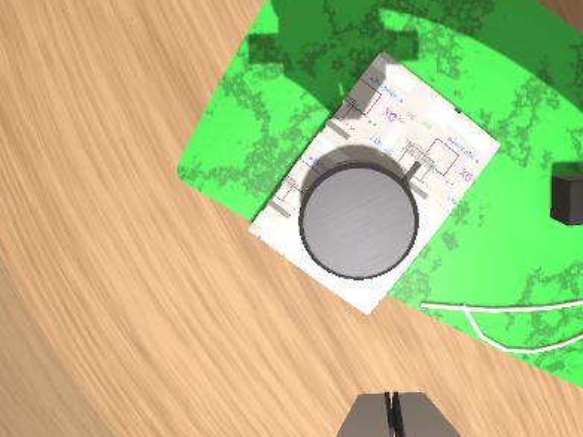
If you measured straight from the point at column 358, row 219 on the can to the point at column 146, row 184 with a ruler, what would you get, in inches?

7.2 inches

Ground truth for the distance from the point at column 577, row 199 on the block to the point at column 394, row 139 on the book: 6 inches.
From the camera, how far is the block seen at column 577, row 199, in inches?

11.7 inches

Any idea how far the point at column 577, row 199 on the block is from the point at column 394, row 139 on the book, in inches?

6 inches

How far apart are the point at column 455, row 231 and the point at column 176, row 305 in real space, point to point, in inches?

9.8 inches

